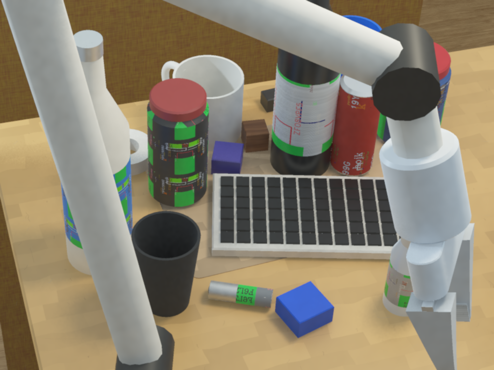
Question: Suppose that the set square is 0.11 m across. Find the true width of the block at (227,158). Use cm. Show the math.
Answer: Distance from the camera: about 142.9 cm
Edges: (211, 157), (242, 160)
Size in pixels = sqrt((242 - 211)^2 + (160 - 157)^2) = 31 px
Focal length: about 1160 px
Physical size = distance from the camera * size in pixels / focal length = 142.9 * 31 / 1160 = 3.8 cm
